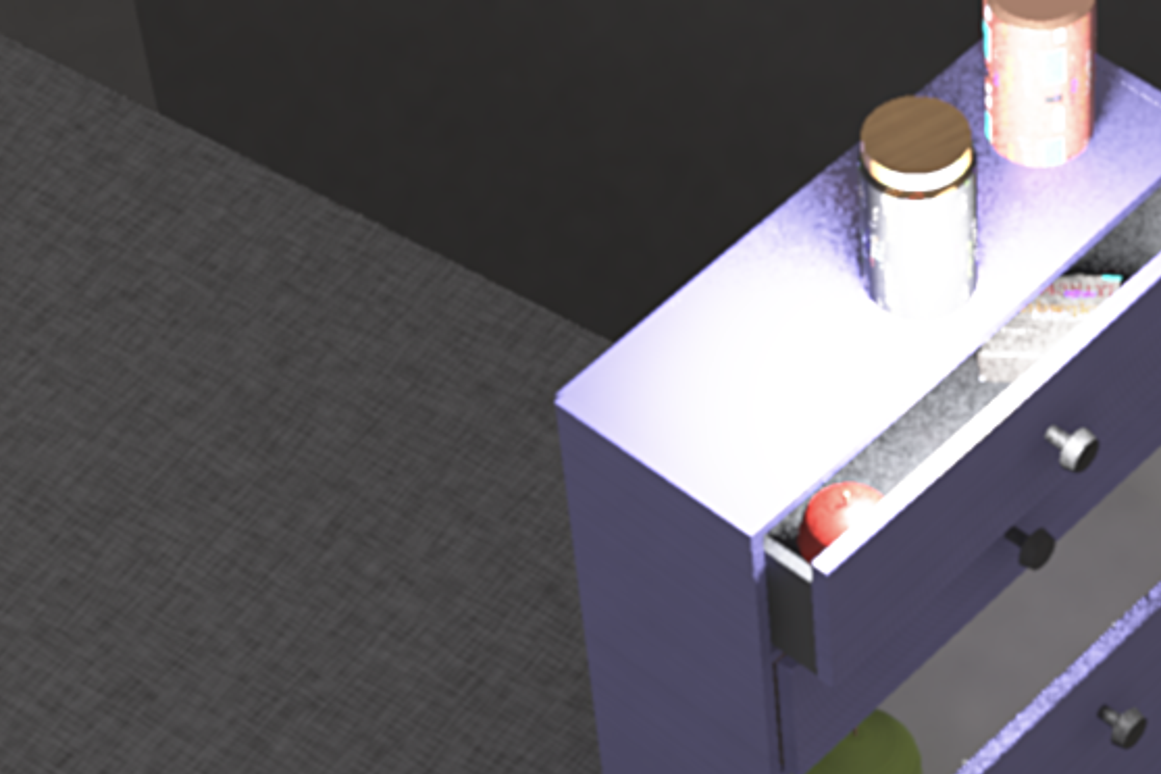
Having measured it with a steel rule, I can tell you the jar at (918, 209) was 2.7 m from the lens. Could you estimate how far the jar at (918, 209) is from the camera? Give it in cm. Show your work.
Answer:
Distance ≈ 270.0 cm (given)
So the depth is 270.0 cm.
